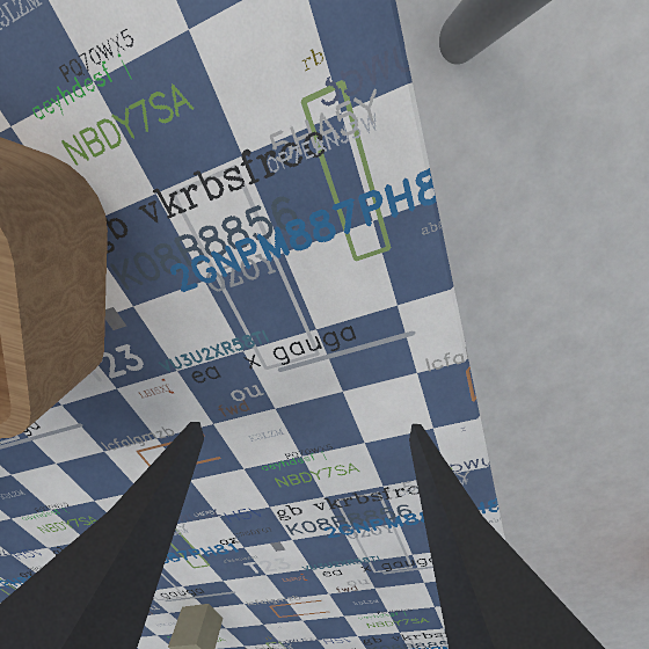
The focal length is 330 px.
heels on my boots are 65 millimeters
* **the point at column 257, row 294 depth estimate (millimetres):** 155
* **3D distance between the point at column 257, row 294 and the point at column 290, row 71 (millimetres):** 86
